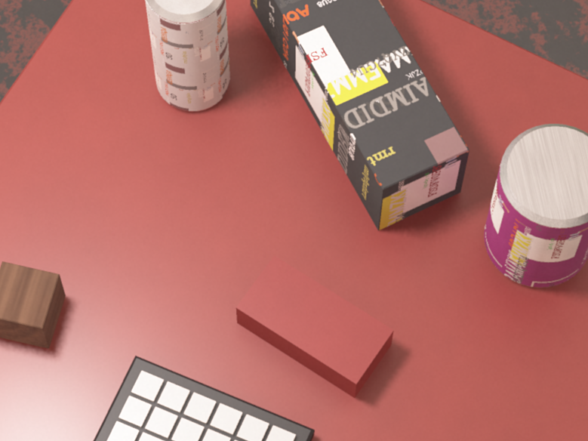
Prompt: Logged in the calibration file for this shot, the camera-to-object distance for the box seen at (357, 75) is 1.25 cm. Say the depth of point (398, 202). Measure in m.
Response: 1.25 m

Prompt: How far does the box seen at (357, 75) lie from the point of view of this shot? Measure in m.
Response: I think there's been a mix-up: it looks like 1.25 m, not 1.25 cm.

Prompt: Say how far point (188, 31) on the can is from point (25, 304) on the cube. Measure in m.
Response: 0.21 m

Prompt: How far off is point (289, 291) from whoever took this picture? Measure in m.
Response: 1.23 m

